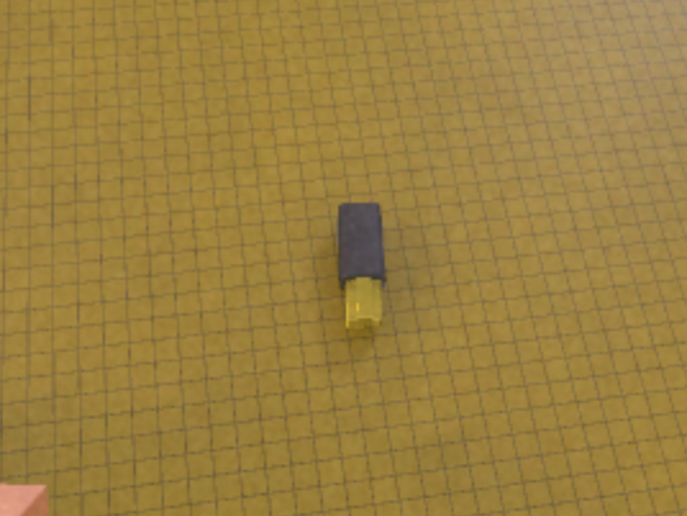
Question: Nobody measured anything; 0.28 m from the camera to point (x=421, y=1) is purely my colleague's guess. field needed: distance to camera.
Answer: approx. 0.362 m

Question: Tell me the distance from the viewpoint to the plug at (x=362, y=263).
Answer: approx. 0.289 m

